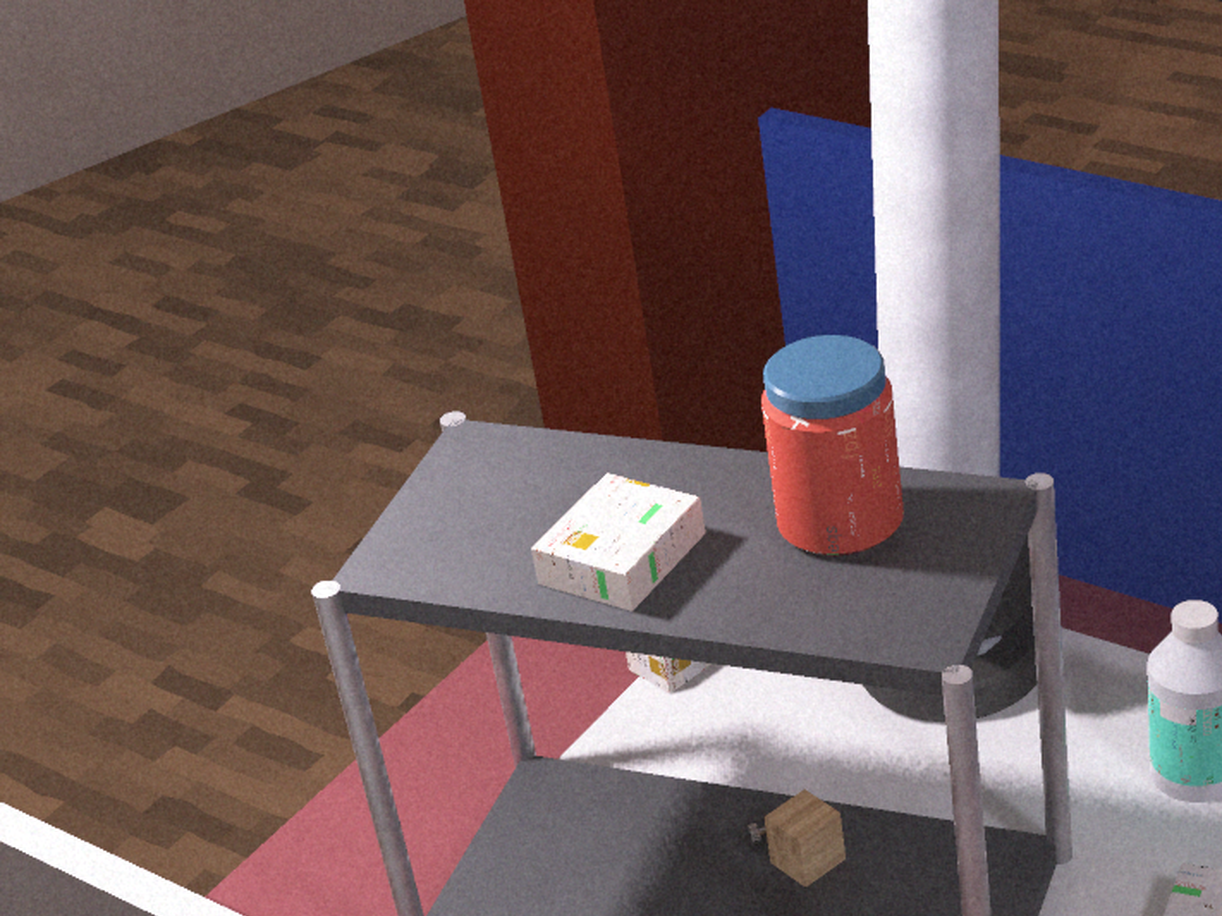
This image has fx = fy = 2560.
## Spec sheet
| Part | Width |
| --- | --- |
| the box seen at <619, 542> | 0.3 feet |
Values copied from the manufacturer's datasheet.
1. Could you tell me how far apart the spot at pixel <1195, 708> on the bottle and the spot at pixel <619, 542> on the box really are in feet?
It comes to 1.5 feet.
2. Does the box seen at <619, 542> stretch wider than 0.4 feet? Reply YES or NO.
NO
